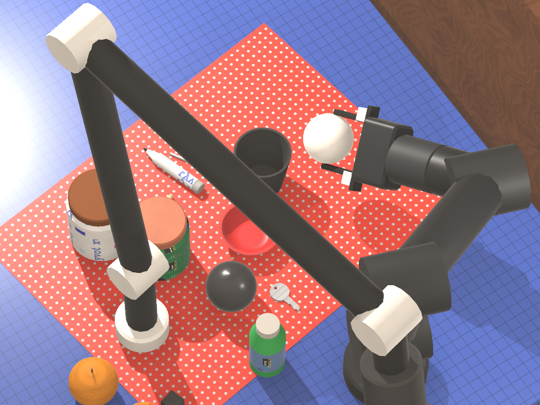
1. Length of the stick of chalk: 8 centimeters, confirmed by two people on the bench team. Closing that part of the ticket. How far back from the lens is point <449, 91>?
380 centimeters.
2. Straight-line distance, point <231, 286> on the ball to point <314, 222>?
18 centimeters.
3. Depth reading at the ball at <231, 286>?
328 centimeters.
